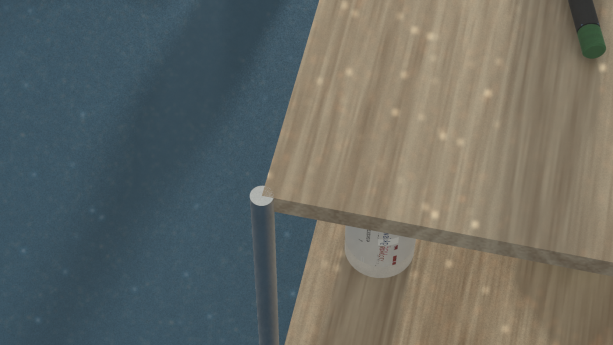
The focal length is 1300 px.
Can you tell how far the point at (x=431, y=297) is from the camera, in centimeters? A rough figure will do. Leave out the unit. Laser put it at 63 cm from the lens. 63
